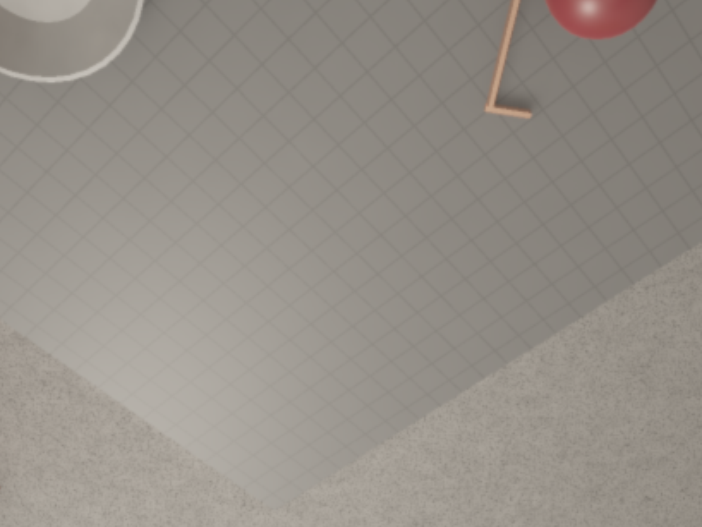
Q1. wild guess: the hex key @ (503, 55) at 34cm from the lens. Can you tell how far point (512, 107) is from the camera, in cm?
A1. 48.7cm.

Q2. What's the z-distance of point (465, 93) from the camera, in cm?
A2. 48.7cm.

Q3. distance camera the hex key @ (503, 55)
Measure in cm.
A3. 46.8cm.

